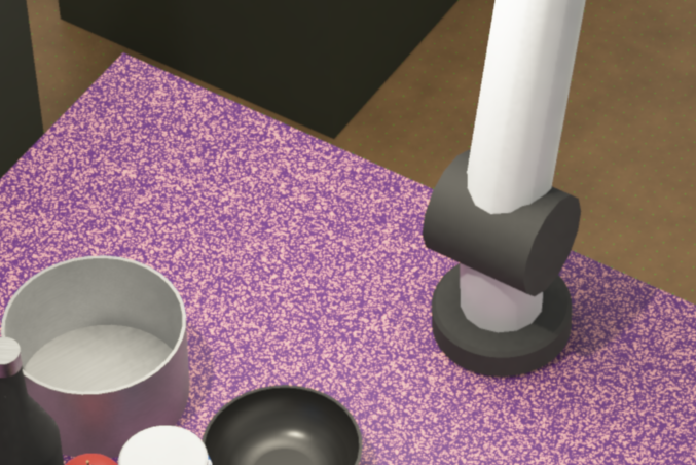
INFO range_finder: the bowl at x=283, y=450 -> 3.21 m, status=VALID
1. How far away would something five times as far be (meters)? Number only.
16.05
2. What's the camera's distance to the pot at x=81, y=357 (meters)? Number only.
3.29
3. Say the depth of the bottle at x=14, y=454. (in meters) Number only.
2.96
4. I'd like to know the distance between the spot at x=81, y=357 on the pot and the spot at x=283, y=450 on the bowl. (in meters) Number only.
0.23
